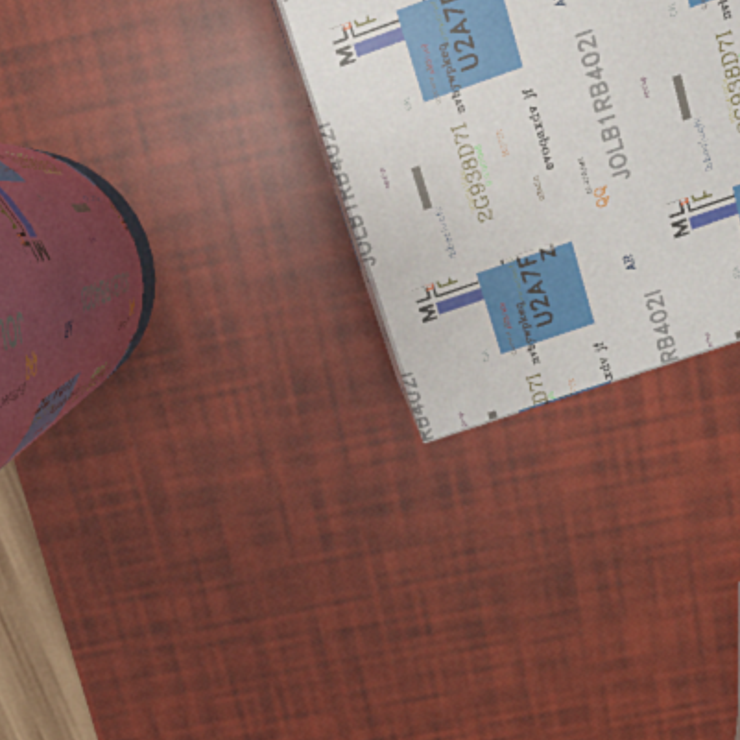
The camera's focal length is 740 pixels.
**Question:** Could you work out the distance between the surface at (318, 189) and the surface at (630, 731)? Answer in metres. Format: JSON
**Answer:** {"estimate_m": 0.186}

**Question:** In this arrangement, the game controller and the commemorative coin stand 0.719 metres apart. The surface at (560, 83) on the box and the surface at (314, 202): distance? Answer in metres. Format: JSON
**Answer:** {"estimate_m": 0.074}

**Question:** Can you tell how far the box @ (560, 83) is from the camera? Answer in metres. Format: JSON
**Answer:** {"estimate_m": 0.139}

